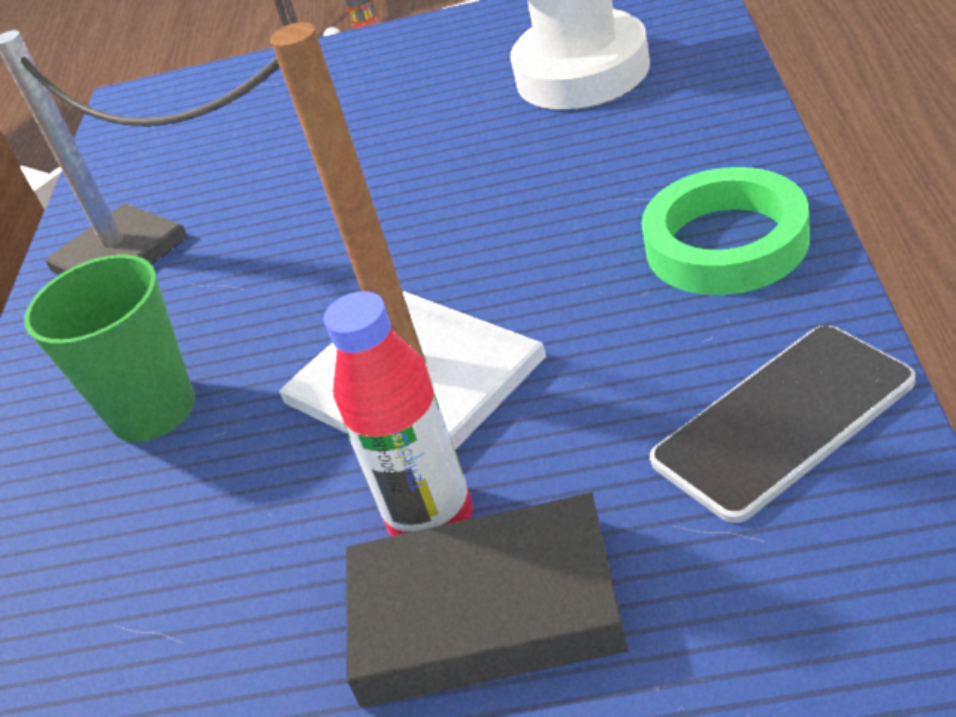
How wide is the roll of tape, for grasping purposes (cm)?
around 10.3 centimeters

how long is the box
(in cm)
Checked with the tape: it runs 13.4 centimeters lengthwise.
13.4 centimeters

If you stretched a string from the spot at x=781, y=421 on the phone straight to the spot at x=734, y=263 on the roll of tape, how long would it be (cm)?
around 12.6 centimeters

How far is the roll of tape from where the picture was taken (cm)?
around 74.1 centimeters

